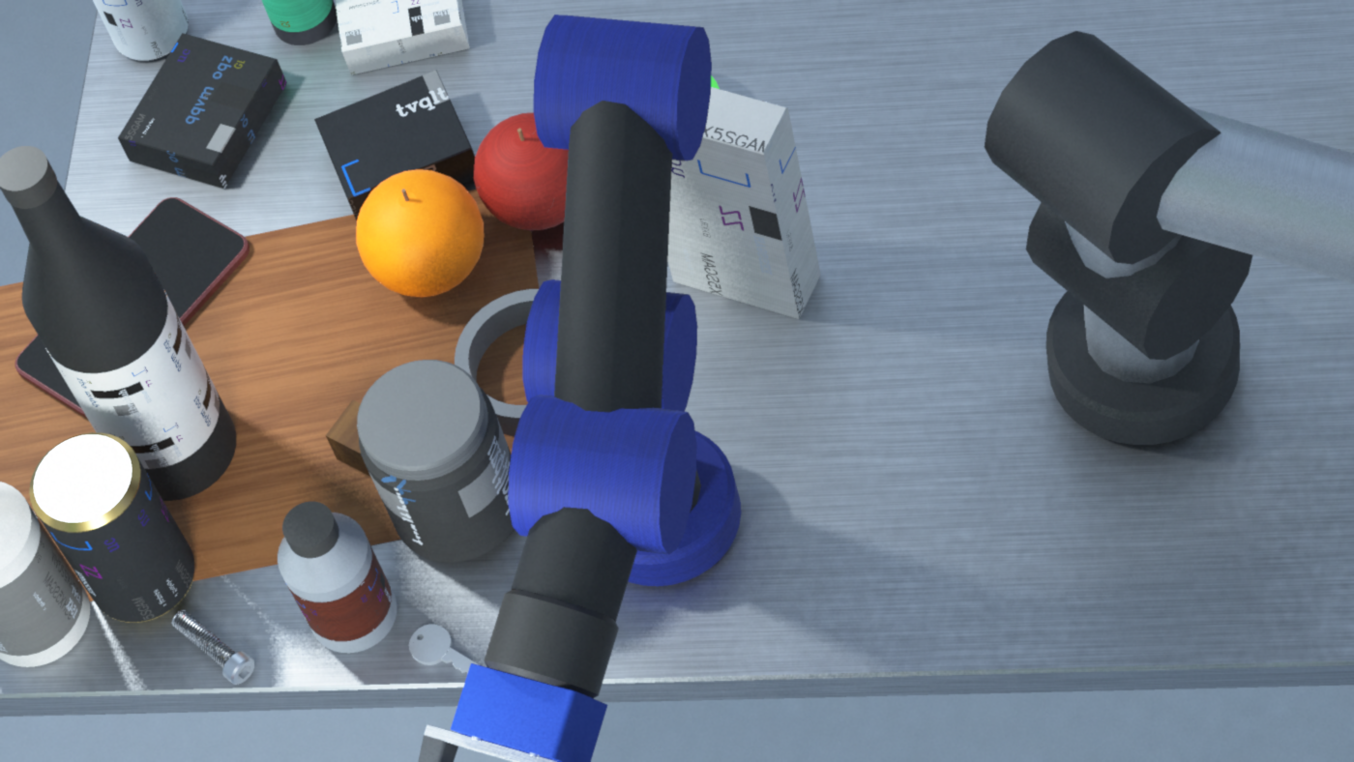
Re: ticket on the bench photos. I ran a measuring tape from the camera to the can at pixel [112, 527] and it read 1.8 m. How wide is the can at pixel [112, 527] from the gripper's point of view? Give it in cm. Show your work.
Distance ~ 180.0 cm (from the question)
Endpoints: (66, 558), (159, 497)
Size in pixels = sqrt((159 - 66)**2 + (558 - 497)**2) = 111 px
Focal length ~ 3100 px
True size = distance * size in pixels / focal length = 180.0 * 111 / 3100 = 6.4 cm
